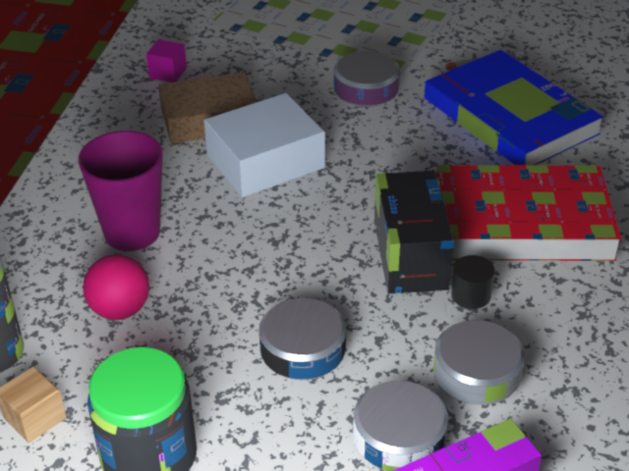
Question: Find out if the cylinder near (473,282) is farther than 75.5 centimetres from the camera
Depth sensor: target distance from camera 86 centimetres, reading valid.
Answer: Yep

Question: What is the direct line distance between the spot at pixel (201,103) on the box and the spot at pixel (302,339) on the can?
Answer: Approximately 31.6 centimetres

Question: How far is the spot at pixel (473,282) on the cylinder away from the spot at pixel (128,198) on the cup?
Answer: Approximately 27.9 centimetres

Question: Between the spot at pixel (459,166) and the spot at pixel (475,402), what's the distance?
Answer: Approximately 25.2 centimetres

